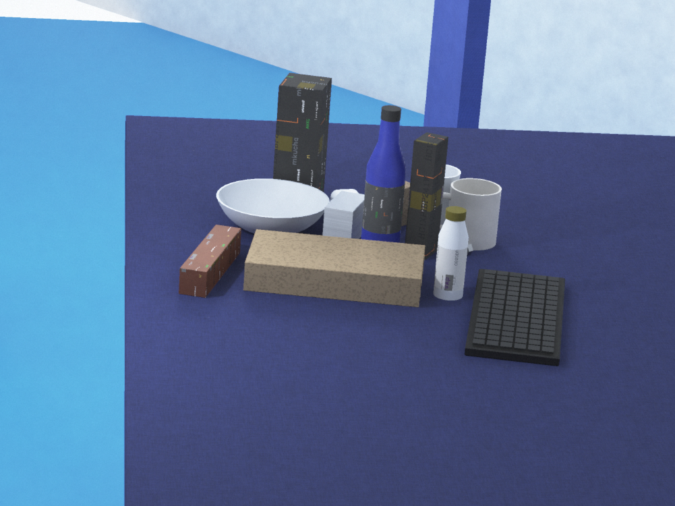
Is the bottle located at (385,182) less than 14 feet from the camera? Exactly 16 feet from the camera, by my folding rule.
No

